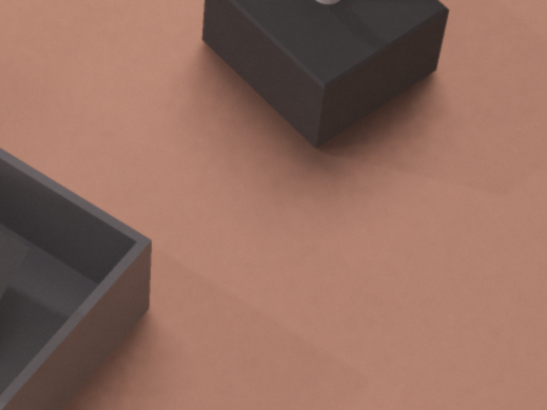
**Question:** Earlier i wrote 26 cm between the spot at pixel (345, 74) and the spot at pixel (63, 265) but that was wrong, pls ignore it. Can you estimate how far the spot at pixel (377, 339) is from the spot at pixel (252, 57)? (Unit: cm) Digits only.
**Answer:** 21

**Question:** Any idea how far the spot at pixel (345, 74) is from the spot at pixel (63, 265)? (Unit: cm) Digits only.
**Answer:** 21

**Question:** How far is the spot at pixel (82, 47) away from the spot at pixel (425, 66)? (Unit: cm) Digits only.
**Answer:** 23

